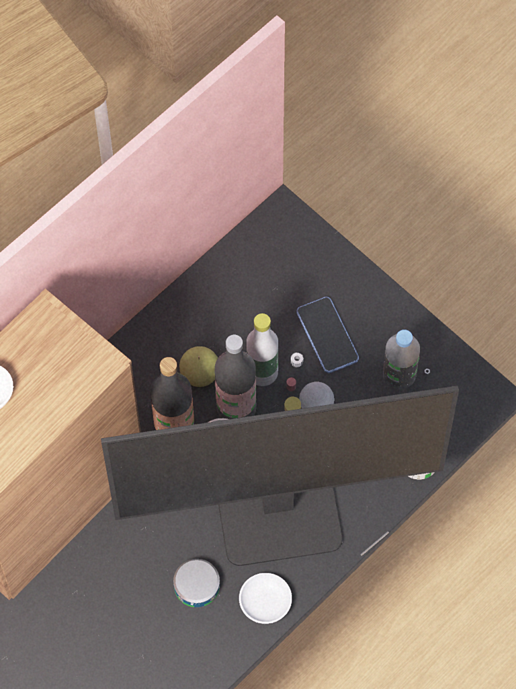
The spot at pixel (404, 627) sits 15.6 ft from the camera.
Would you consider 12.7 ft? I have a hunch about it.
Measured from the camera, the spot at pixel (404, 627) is 15.6 ft away.
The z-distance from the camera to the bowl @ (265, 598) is 13.5 ft.
